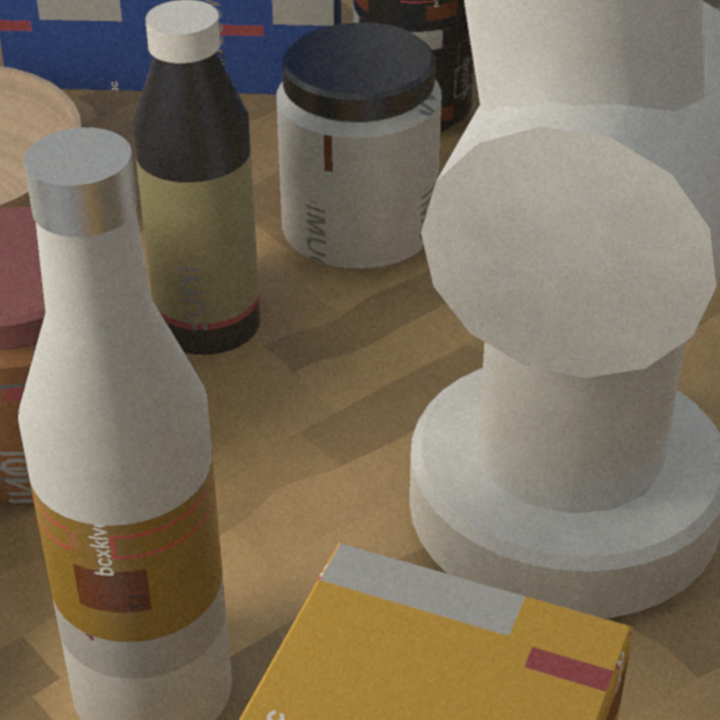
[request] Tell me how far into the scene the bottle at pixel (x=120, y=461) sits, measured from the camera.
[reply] roughly 47.8 cm
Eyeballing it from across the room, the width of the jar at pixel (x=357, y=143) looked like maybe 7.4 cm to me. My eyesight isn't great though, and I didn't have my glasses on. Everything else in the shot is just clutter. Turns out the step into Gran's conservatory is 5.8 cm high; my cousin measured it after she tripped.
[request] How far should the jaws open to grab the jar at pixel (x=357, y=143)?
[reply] roughly 7.6 cm
